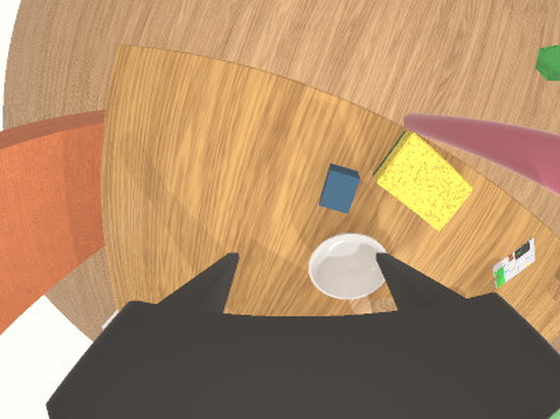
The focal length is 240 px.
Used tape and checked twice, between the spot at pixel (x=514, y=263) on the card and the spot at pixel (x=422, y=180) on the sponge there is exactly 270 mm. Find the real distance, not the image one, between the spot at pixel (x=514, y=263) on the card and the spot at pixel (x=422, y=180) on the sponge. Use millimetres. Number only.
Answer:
270
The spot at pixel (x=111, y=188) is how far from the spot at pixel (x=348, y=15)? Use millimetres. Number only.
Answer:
1205
